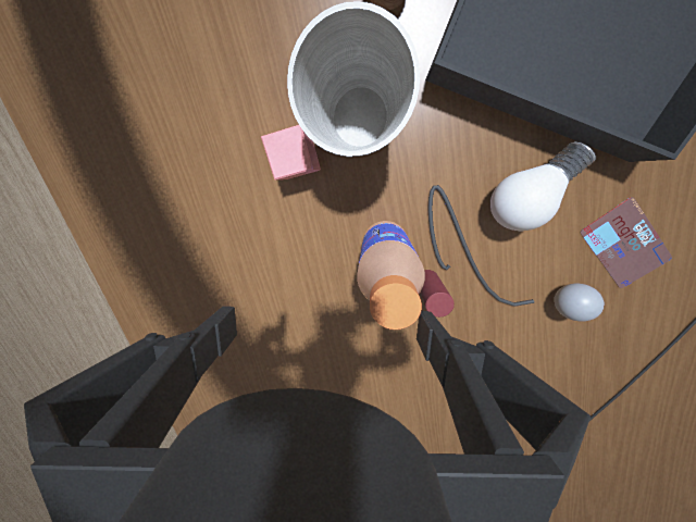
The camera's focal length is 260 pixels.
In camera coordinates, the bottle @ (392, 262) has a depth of 6.9 inches.
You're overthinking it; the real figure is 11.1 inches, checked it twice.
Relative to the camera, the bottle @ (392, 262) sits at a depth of 11.1 inches.
